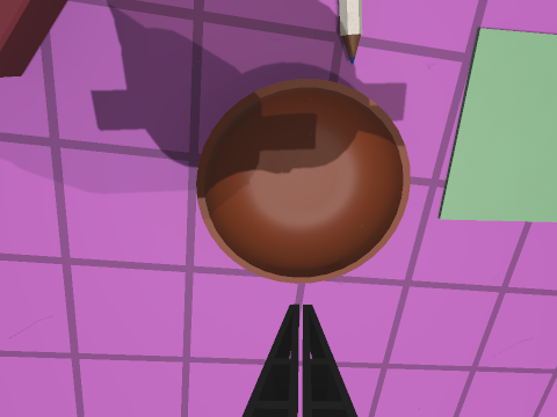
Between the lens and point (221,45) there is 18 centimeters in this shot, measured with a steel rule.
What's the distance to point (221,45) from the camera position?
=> 18 centimeters from the camera.
